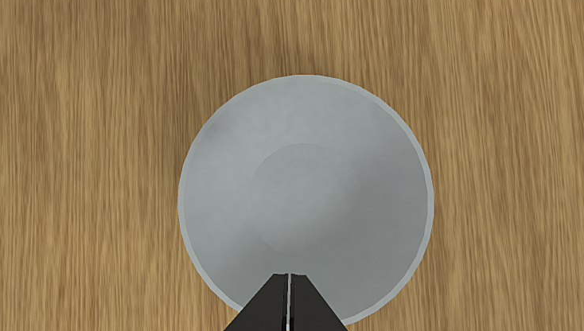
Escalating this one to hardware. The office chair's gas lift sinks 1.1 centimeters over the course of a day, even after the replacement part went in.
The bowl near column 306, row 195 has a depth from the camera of 23.6 centimeters.
